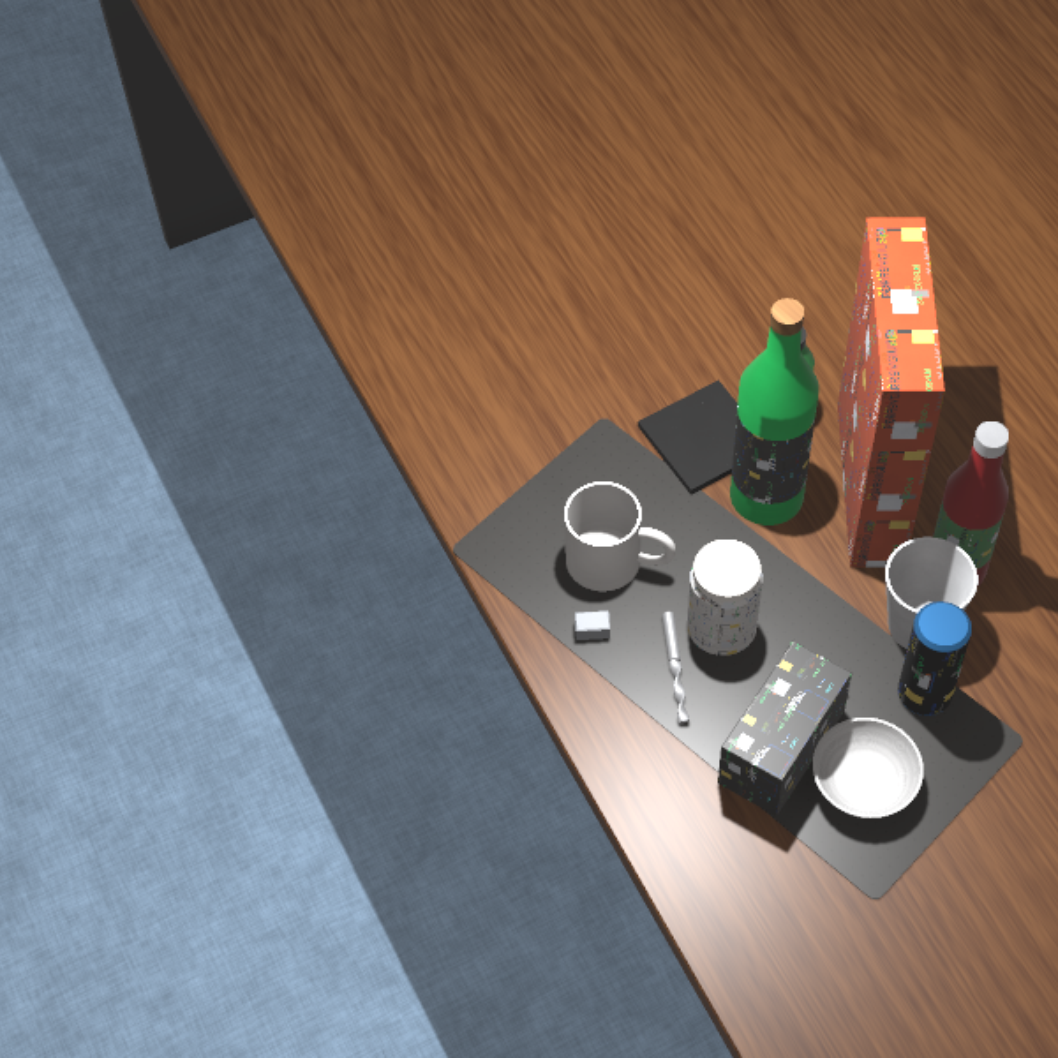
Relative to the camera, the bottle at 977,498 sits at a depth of 1.96 m.
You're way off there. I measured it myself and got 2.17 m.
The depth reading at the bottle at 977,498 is 2.17 m.
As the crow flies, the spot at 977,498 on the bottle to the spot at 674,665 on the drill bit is 0.37 m.
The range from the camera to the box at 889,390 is 2.05 m.
